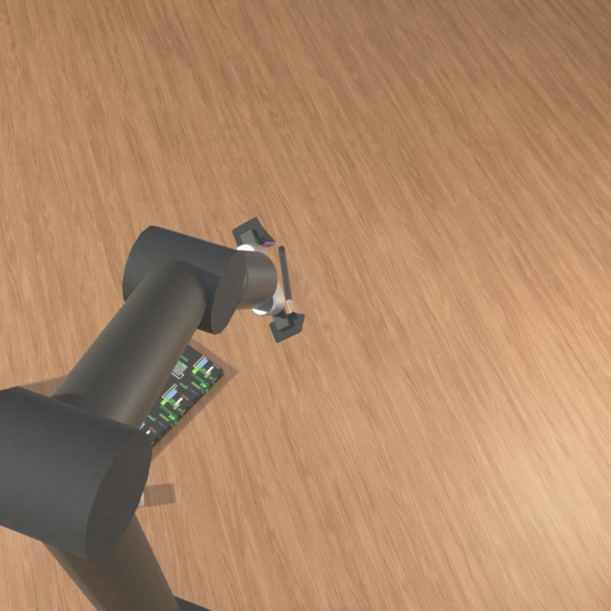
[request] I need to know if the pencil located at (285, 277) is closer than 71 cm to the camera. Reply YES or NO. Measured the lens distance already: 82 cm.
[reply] NO
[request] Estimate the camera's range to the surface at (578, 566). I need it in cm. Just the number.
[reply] 90
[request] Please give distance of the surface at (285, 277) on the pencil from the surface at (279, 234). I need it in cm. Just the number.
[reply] 36
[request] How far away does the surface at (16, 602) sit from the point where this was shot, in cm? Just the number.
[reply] 87
